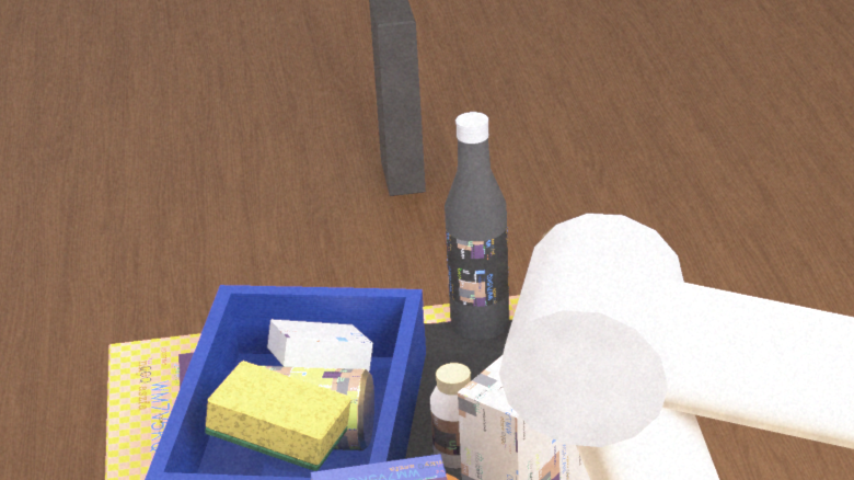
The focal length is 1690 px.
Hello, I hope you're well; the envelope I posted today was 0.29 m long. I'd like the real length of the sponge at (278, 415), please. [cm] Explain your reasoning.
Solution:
Depth: about 145.0 cm
Endpoints: (212, 393), (342, 437)
Size in the image = sqrt((342 - 212)^2 + (437 - 393)^2) = 137 px
True size = depth * size in the image / focal length = 145.0 * 137 / 1690 = 11.8 cm
